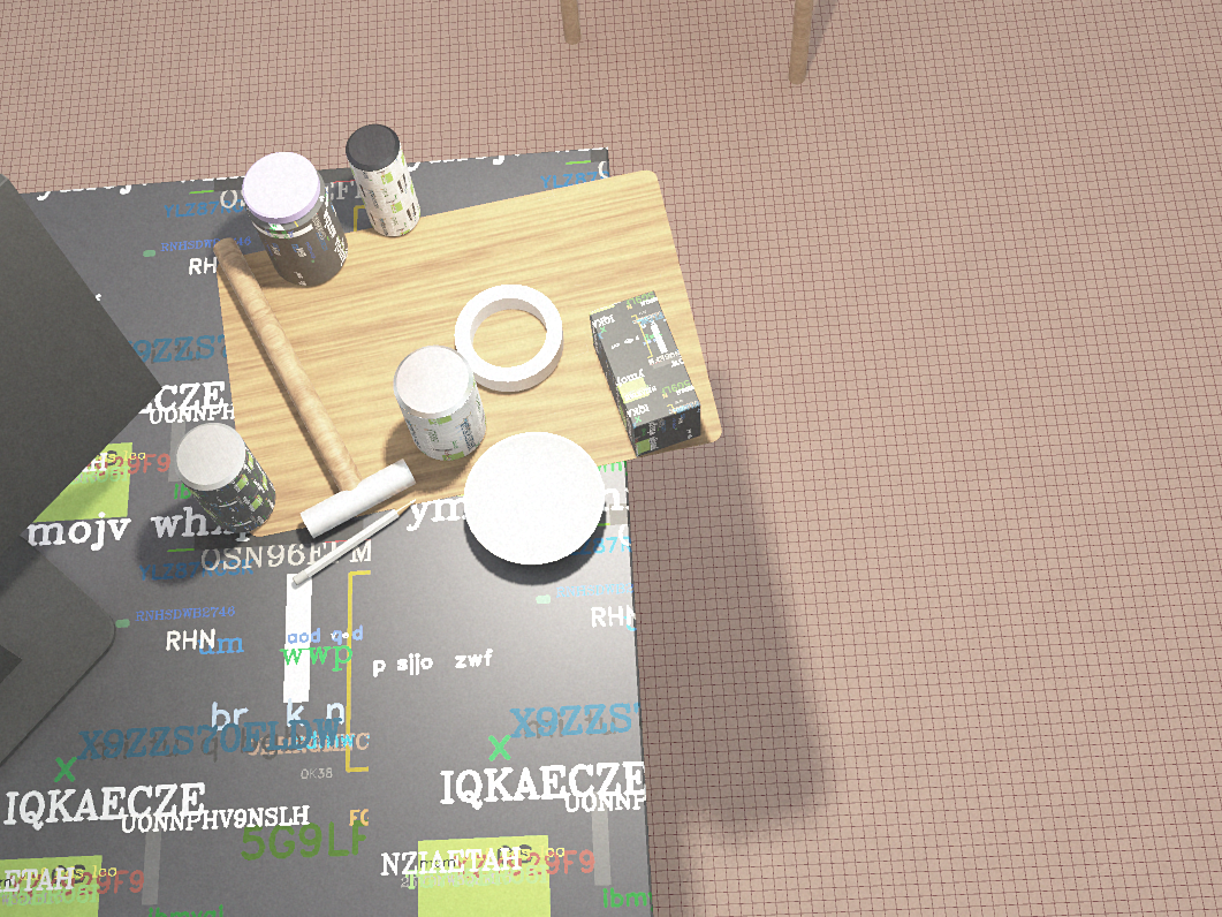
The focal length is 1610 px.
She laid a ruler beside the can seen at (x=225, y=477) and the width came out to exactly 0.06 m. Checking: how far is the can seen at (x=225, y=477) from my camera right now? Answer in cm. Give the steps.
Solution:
True span = 6.0 cm (from the question)
Edges: (196, 497), (254, 458)
Apparent span = √((254 - 196)² + (497 - 458)²) = 70 px
Distance from the camera = focal length · true span / apparent span = 1610 · 6.0 / 70 = 138.0 cm
